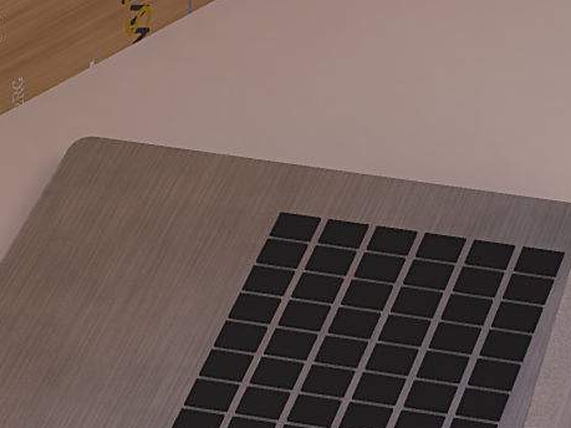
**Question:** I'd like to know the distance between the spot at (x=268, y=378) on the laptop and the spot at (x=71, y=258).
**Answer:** 0.11 m

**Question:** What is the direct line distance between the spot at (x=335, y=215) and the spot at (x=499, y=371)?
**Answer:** 0.12 m

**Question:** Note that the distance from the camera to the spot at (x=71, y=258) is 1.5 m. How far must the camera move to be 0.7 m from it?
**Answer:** 0.8 m

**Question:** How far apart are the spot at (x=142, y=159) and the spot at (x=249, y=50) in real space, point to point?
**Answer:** 0.11 m

